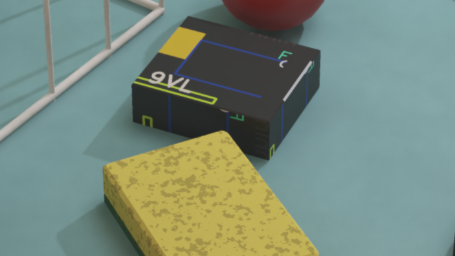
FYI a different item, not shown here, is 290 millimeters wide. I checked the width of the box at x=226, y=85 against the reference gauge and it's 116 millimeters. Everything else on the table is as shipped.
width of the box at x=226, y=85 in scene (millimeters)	116
